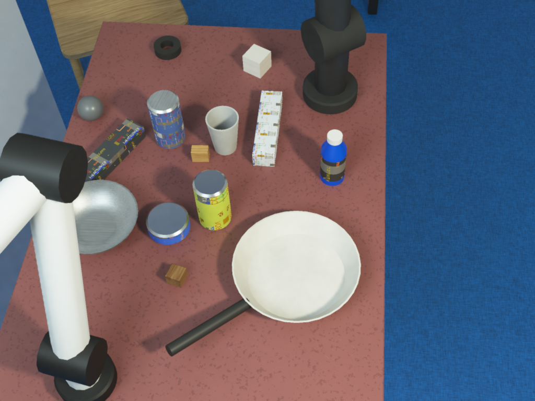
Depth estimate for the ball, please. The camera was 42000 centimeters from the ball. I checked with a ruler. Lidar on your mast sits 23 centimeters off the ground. I think there's been a mix-up: it looks like 161 centimeters, not 42000 centimeters.
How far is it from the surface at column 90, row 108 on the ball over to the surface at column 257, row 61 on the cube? 39 centimeters
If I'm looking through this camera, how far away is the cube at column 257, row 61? 168 centimeters
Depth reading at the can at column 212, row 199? 138 centimeters
